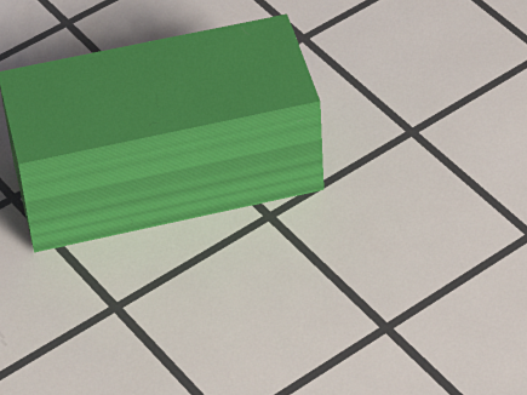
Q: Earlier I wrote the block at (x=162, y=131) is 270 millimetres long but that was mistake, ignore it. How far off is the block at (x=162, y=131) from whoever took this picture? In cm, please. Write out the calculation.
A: True size ≈ 7.3 cm
Edge pixels: (13, 162), (318, 97)
Size in the image = √((318 - 13)² + (162 - 97)²) = 312 px
Focal length ≈ 2200 px
Distance = focal length · true size / size in the image = 2200 · 7.3 / 312 = 51.5 cm
